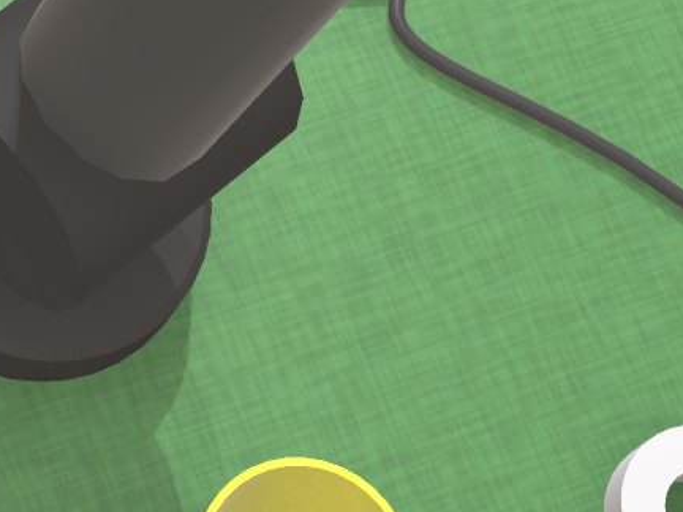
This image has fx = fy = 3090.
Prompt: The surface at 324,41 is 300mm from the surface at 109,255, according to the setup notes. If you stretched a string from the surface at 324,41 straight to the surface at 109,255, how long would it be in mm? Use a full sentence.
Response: The segment joining the surface at 324,41 and the surface at 109,255 has a length of 300mm.

